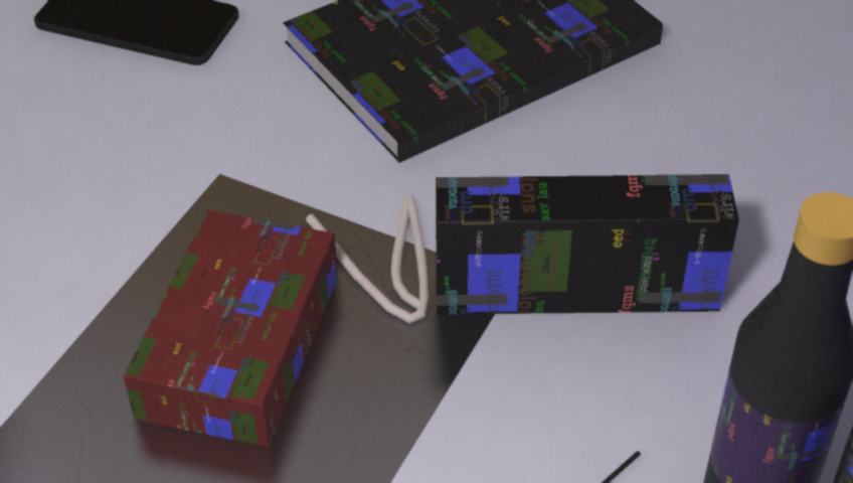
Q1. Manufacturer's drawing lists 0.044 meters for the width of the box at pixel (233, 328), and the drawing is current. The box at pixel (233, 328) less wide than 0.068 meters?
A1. yes

